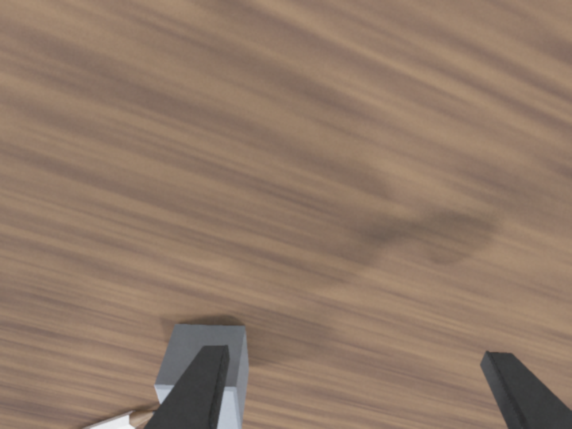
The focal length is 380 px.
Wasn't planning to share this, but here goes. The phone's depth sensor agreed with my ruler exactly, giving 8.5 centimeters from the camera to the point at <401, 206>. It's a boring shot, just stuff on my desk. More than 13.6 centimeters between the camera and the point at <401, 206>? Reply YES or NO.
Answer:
NO.
